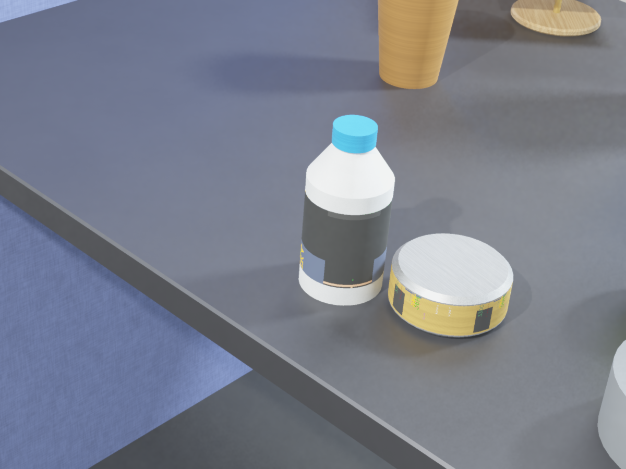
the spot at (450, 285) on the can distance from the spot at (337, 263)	8 centimeters
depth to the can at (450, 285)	81 centimeters
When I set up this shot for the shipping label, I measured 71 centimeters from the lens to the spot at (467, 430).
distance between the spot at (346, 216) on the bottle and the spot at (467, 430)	16 centimeters
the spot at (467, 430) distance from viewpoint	71 centimeters
